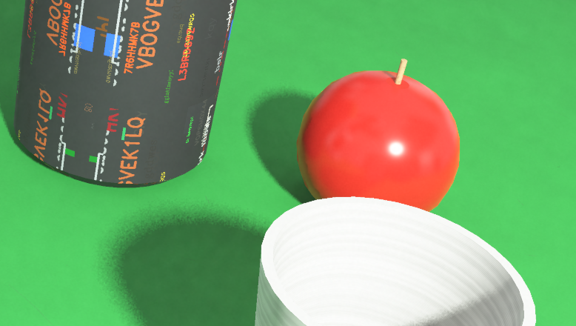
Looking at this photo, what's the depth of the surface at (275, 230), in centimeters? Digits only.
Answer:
28
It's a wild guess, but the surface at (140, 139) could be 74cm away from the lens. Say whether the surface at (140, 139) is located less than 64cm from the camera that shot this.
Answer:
Yep
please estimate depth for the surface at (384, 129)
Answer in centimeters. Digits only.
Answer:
40
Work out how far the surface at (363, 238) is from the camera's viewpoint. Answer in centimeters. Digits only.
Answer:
30
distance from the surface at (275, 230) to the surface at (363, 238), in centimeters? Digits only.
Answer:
4
